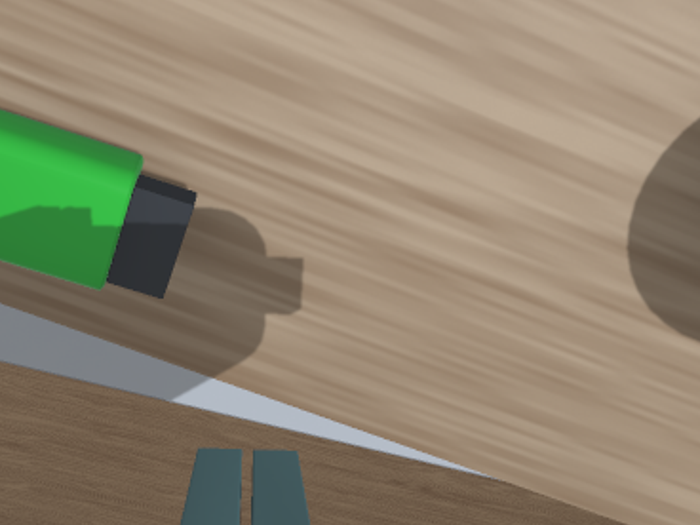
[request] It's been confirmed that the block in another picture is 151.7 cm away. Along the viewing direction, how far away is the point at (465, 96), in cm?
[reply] around 16.7 cm
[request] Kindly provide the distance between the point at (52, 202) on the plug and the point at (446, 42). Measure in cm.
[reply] around 8.2 cm
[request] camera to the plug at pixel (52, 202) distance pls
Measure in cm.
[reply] around 15.2 cm
